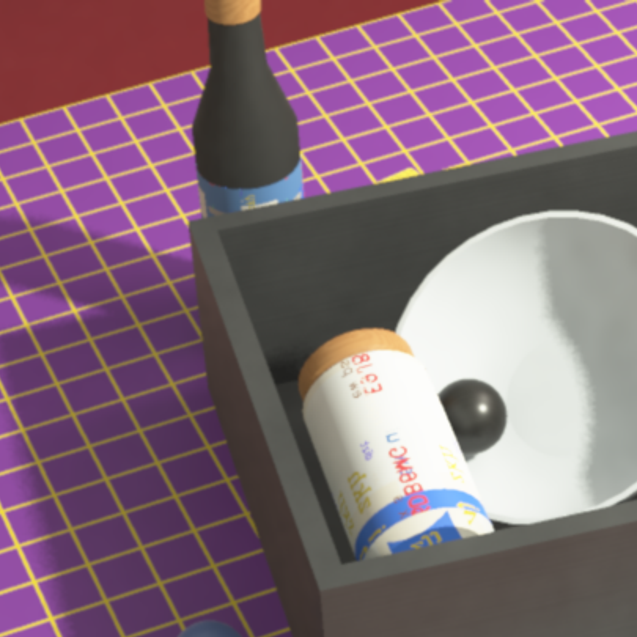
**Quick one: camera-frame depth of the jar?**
I'd estimate 1.23 m.

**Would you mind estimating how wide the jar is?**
Around 0.06 m, I'd say.

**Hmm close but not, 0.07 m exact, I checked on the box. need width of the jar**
0.07 m wide.

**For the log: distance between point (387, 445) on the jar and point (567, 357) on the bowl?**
0.17 m

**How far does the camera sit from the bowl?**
1.45 m from the camera.

